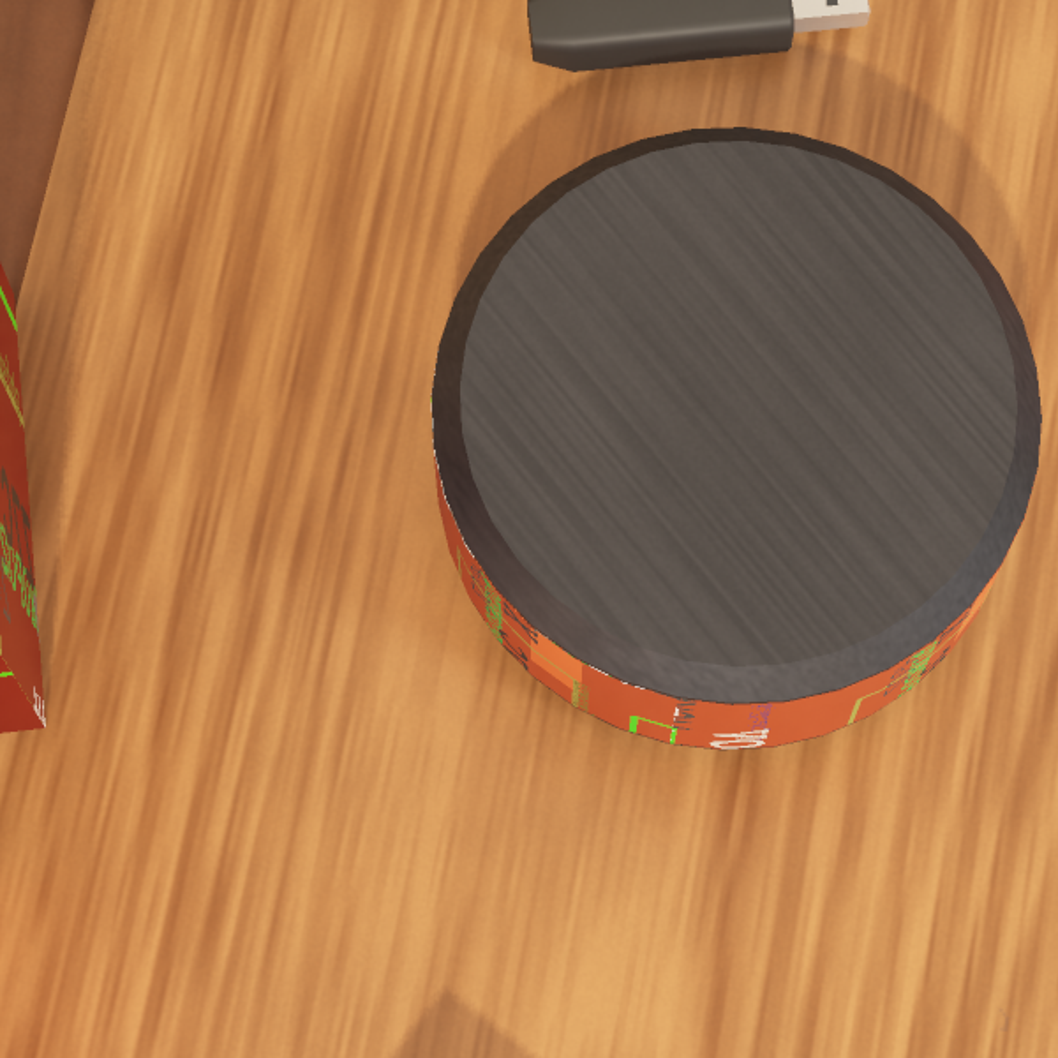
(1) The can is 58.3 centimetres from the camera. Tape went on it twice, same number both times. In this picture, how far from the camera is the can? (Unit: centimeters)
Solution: 58.3cm
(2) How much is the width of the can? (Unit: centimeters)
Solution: About 11.4cm
